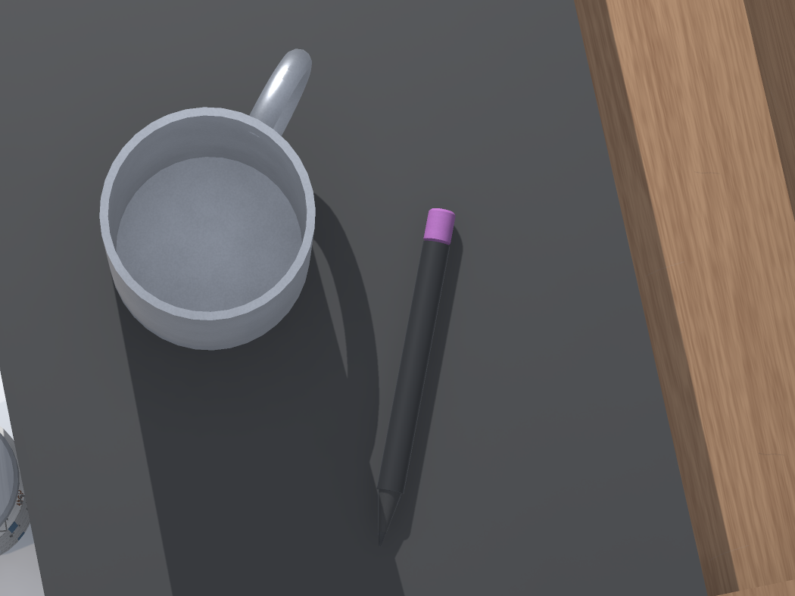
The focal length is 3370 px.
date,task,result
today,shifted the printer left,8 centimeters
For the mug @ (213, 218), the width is 8 centimeters.
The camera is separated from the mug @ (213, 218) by 127 centimeters.
